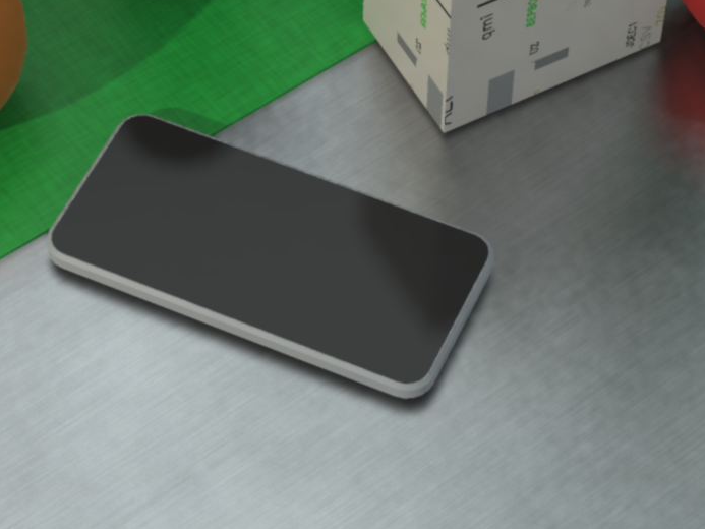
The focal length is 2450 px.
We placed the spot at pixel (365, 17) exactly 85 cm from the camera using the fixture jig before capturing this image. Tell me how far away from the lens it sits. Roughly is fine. 85 cm
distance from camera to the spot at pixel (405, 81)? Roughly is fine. around 84 cm
